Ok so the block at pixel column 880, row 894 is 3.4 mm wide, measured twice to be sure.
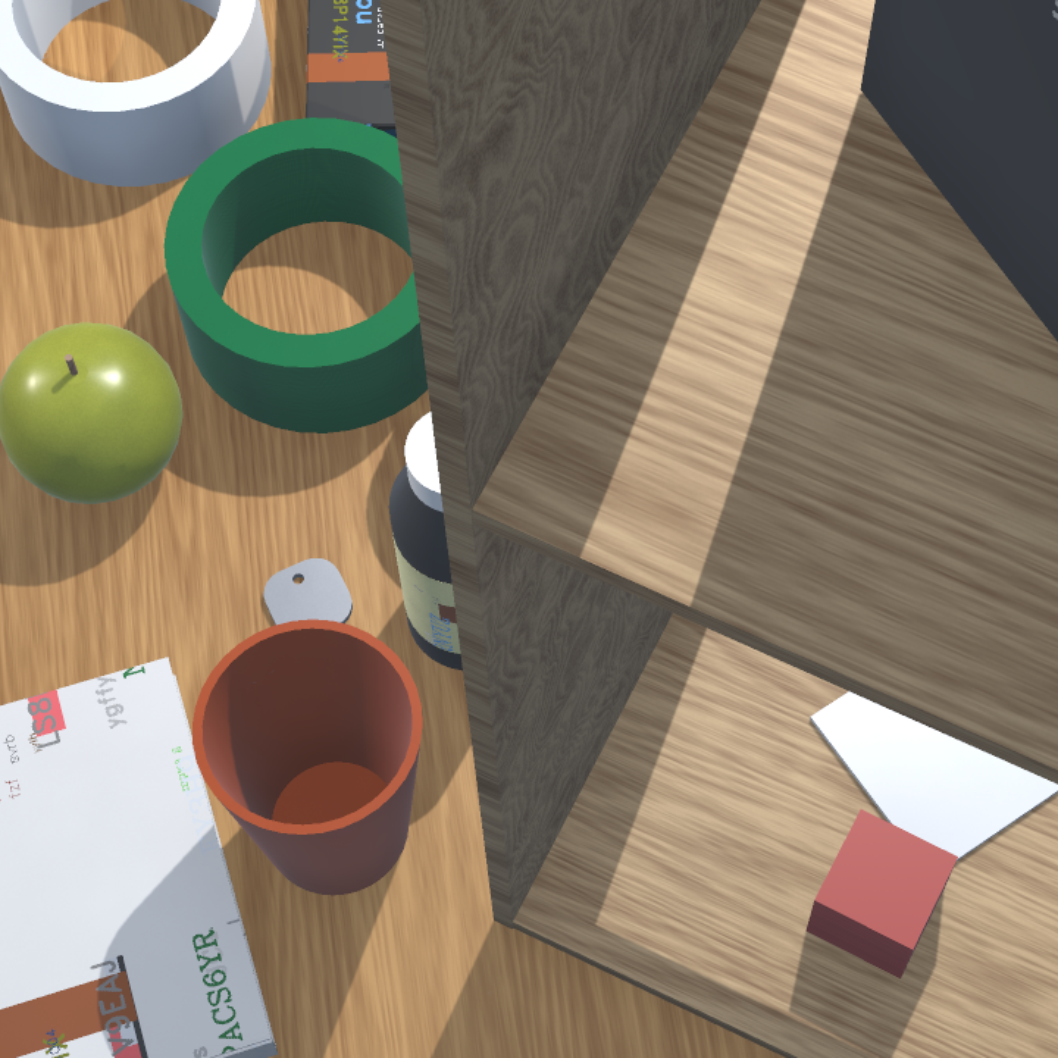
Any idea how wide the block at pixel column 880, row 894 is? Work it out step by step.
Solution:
3.4 mm can't be right, so I'll go by the picture.
Distance: about 77.1 cm
Endpoints: (830, 868), (929, 917)
Apparent size = sqrt((929 - 830)^2 + (917 - 868)^2) = 110 px
Focal length: about 2480 px
Actual size = distance * apparent size / focal length = 77.1 * 110 / 2480 = 3.4 cm
